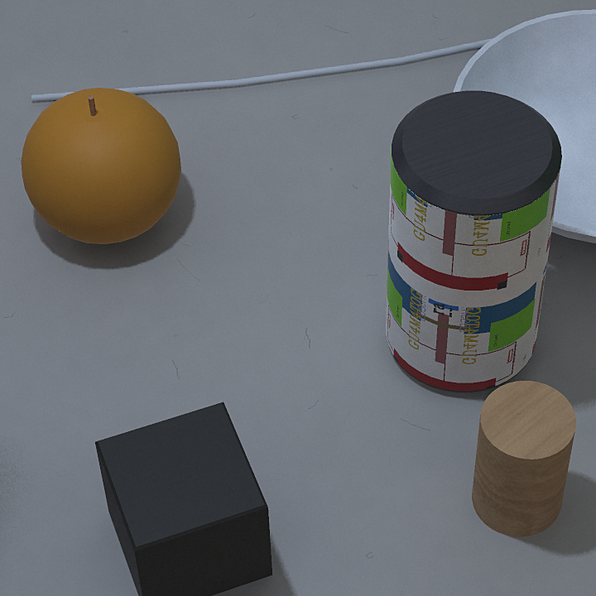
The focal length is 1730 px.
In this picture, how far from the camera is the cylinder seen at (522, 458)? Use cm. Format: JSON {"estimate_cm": 65.2}
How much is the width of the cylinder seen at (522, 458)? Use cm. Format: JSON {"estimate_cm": 3.6}
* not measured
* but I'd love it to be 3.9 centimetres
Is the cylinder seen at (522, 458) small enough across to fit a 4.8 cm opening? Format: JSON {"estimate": true}
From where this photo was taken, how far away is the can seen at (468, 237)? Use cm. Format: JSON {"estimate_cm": 65.8}
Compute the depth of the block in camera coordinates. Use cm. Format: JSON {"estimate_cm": 64.2}
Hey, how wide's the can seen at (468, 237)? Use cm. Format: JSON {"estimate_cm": 6.4}
